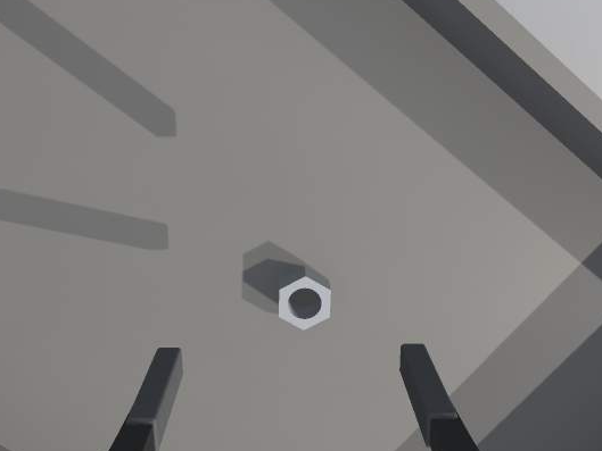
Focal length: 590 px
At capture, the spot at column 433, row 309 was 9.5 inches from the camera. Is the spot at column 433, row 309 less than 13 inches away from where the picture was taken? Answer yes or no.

Yes.

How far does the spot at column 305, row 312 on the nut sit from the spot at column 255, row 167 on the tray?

2.4 inches.

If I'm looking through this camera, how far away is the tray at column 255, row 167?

8.7 inches.

